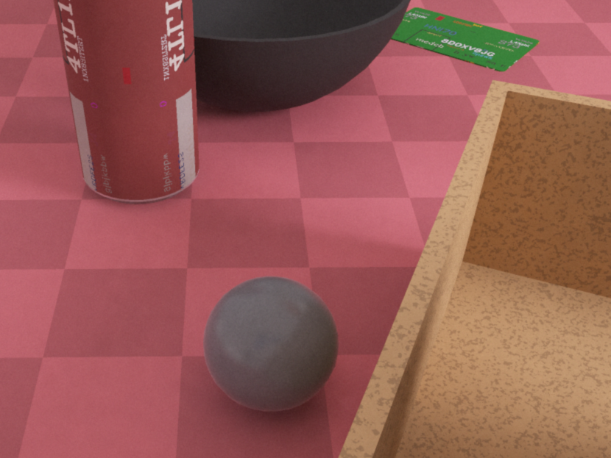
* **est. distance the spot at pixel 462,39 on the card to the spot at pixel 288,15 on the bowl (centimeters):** 10.8
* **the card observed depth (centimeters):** 45.5
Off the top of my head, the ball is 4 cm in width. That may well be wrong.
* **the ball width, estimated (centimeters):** 4.1
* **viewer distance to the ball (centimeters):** 21.6
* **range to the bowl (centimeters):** 44
